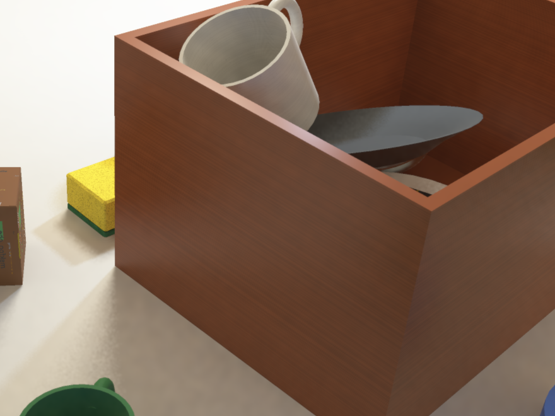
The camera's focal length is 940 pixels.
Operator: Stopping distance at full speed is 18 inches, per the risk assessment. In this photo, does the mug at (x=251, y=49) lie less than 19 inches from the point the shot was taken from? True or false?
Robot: False.
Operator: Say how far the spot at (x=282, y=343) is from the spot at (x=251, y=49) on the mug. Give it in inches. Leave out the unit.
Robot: 9
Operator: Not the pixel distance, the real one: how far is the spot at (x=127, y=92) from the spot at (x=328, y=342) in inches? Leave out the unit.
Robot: 10
